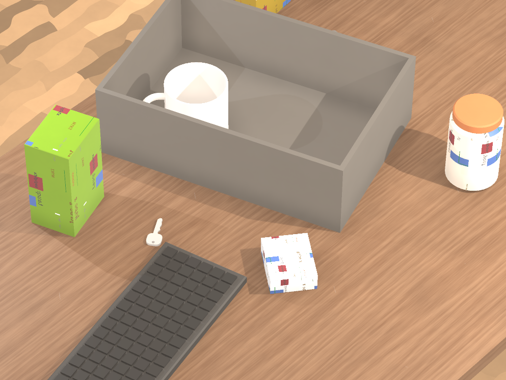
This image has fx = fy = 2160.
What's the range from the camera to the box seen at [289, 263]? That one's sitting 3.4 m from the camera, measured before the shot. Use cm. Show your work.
Distance from the camera ≈ 340.0 cm (your figure)
So the depth is 340.0 cm.
